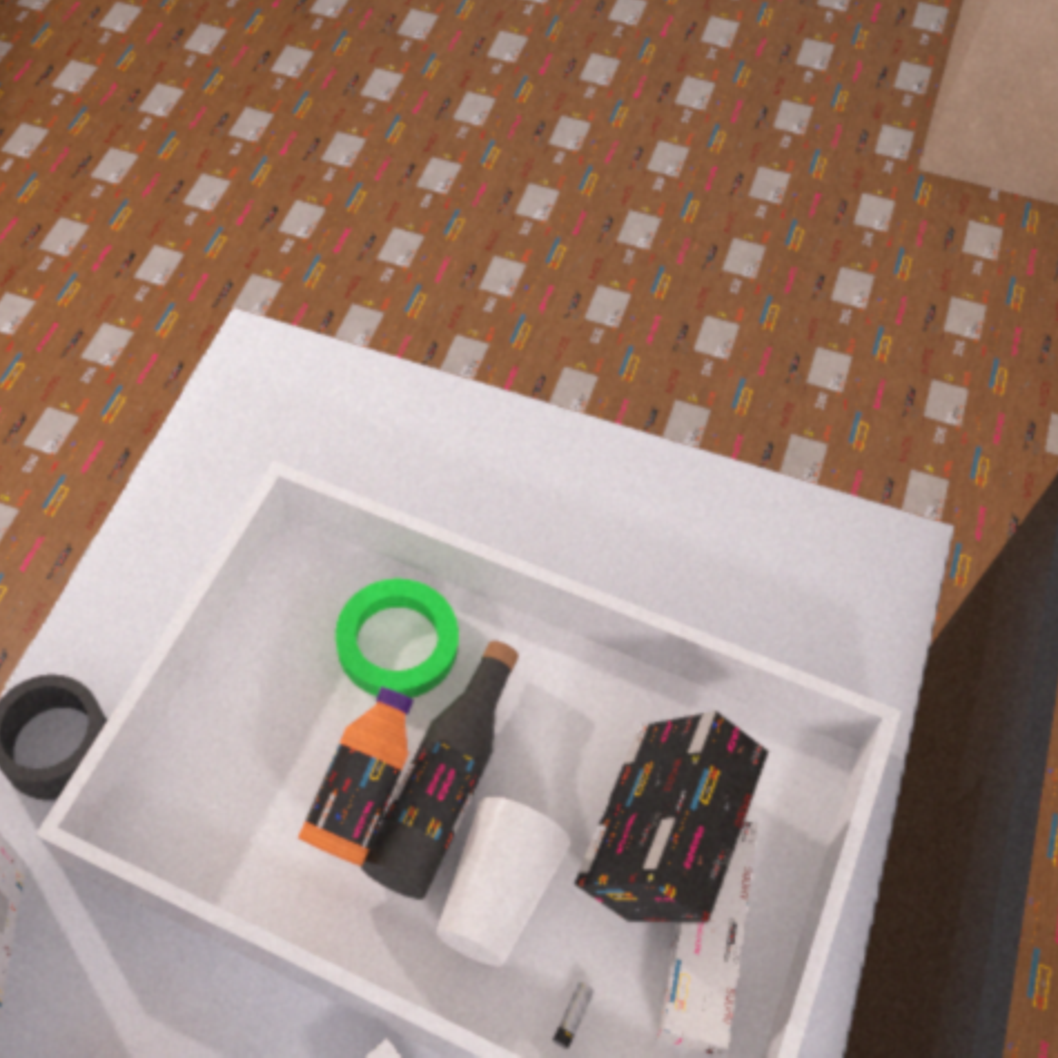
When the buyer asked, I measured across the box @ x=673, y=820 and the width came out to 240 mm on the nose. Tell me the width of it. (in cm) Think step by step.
True span = 24.0 cm (from the question)
No estimate is needed, so the answer is 24.0 cm.
